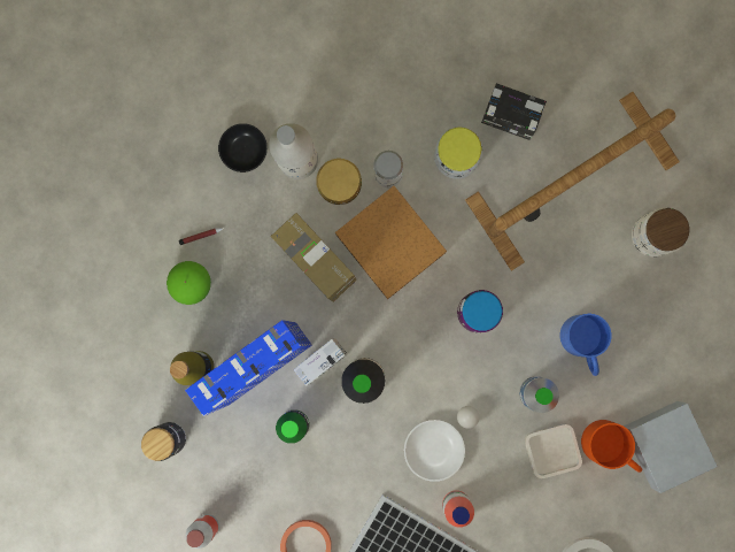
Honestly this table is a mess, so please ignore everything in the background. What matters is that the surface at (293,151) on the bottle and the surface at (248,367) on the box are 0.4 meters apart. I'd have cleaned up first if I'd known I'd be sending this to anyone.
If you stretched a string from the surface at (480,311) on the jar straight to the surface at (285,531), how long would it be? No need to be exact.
0.6 meters
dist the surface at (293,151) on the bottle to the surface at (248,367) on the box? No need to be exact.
It's 0.4 meters.
